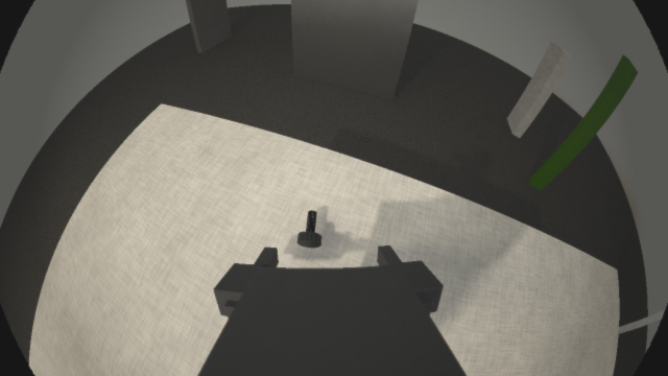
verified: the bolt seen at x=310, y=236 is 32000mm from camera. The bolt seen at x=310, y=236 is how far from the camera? Roughly 161mm. The 32000mm figure must have the wrong number or unit.
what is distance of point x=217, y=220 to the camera 181mm
